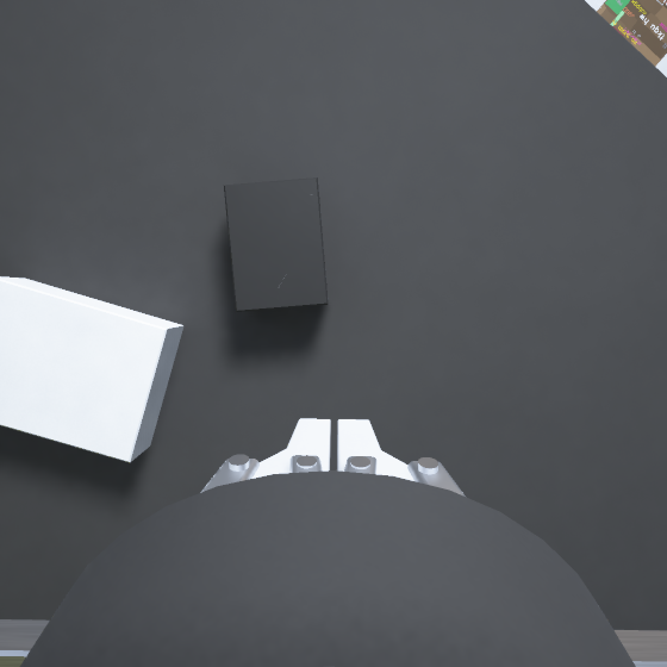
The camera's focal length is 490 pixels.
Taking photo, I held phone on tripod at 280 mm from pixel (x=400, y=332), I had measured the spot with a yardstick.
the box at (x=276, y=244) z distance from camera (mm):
248
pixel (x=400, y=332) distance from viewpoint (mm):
280
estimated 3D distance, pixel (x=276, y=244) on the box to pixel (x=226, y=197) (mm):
34
